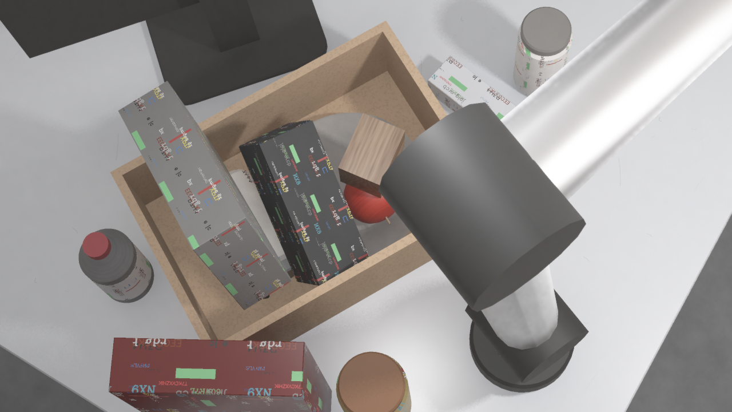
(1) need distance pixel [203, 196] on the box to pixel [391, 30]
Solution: around 356 mm
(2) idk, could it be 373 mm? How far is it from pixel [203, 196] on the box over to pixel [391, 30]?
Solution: around 356 mm
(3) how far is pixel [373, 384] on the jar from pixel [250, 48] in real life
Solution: around 516 mm
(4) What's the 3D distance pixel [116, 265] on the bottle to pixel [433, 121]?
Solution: around 416 mm
